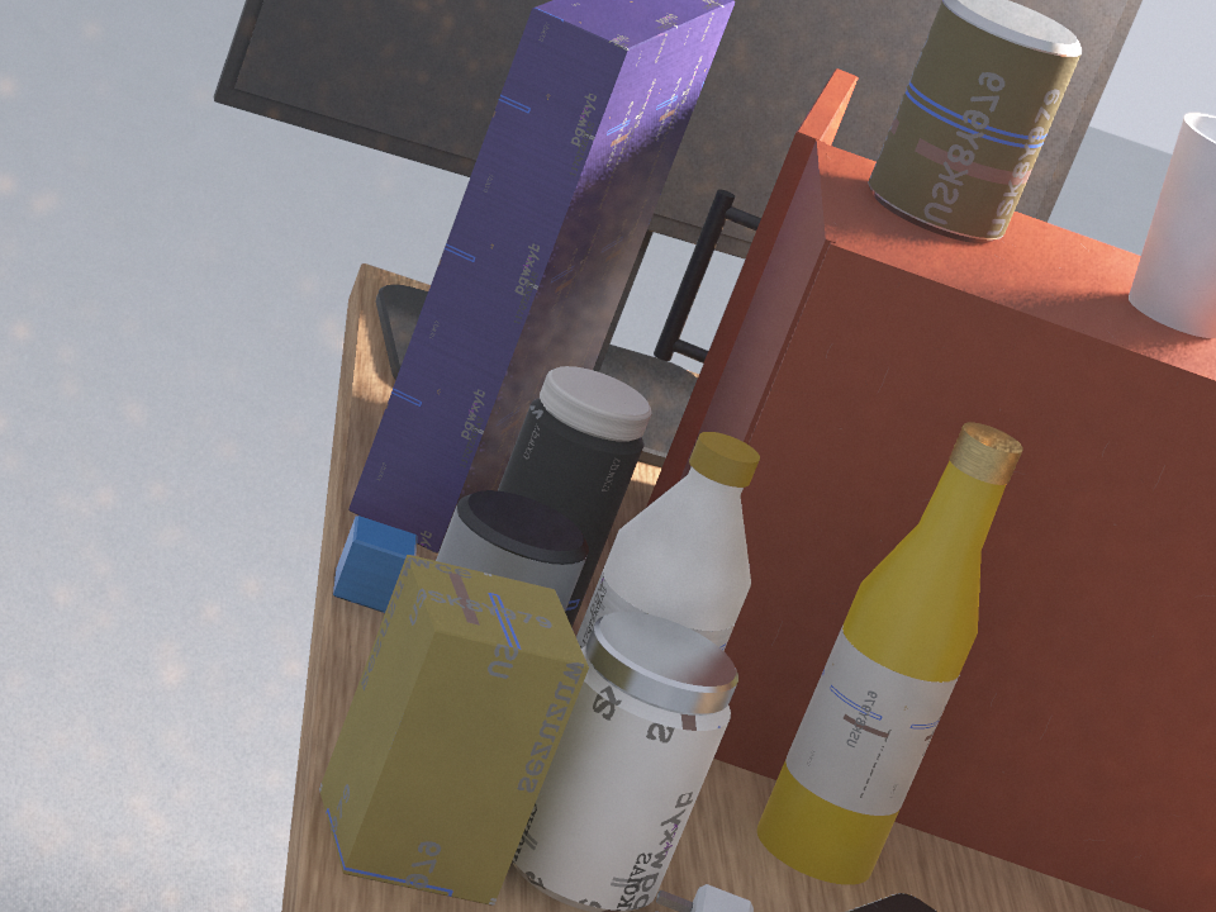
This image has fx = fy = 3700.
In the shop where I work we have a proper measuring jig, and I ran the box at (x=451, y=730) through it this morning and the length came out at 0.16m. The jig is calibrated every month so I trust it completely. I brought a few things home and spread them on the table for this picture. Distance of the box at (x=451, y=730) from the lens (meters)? 1.78m.
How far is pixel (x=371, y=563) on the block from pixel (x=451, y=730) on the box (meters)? 0.32m.
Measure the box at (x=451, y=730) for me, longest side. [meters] 0.16m.
